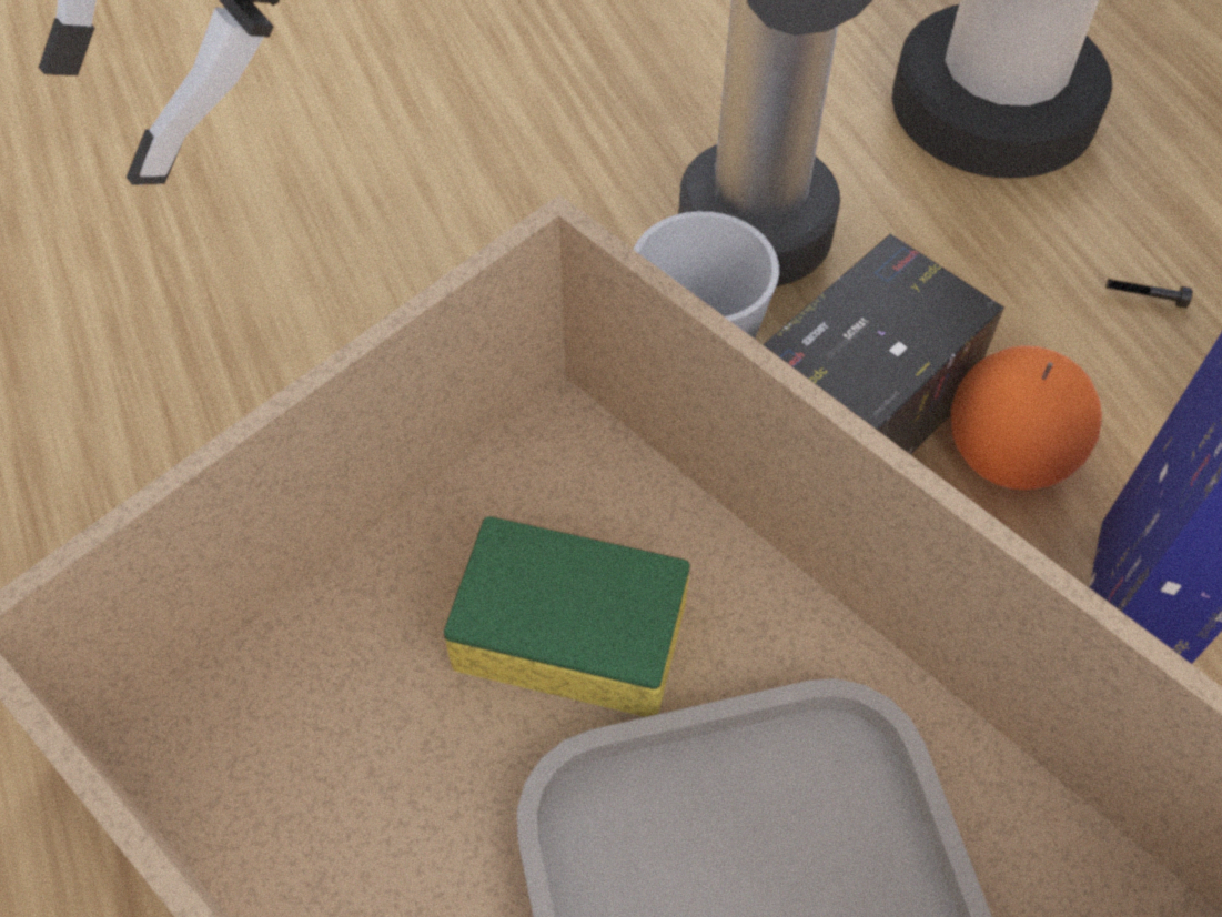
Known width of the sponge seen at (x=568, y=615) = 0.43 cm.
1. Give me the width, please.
That 0.43 cm doesn't fit this picture. I'd estimate 9.5 cm.
